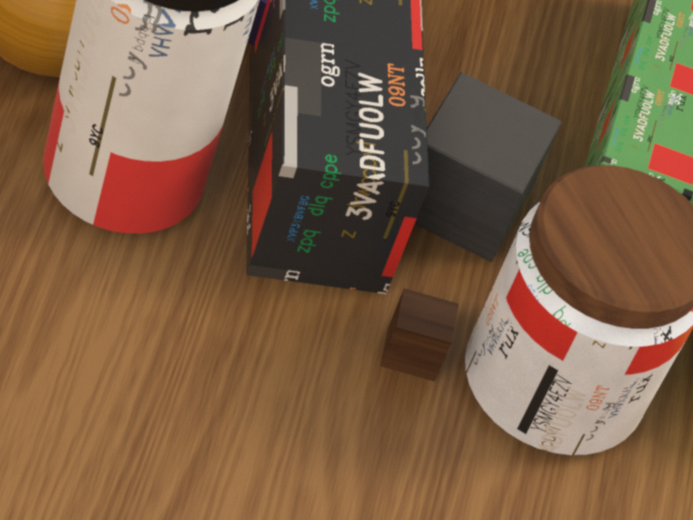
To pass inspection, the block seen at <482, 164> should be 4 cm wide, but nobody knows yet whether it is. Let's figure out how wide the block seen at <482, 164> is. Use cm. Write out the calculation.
Depth ≈ 105.5 cm
Opposite edges: (428, 142), (528, 193)
Apparent size = √((528 - 428)² + (193 - 142)²) = 112 px
Focal length ≈ 2520 px
Physical size = depth × apparent size / focal length = 105.5 × 112 / 2520 = 4.7 cm
